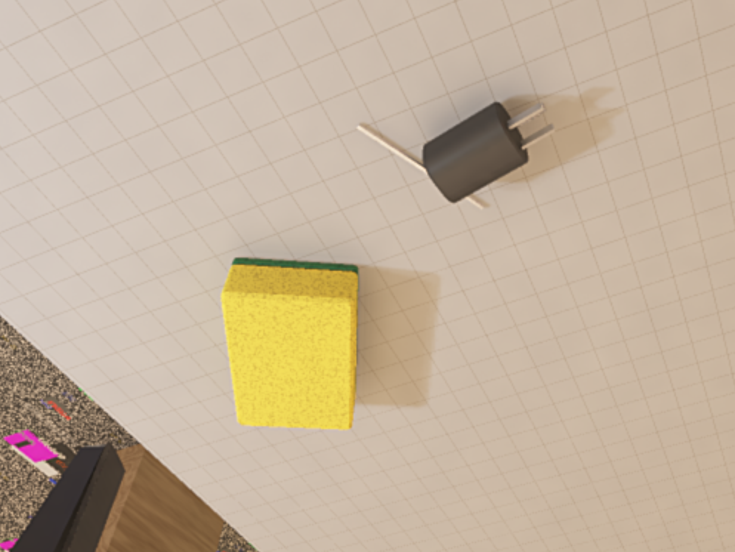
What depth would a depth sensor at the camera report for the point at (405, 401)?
Estimated at 499 mm.

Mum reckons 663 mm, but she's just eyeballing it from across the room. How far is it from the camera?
499 mm.

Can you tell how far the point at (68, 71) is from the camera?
I'd estimate 366 mm.

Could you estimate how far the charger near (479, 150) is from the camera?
Around 341 mm.

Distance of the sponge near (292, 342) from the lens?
Estimated at 423 mm.

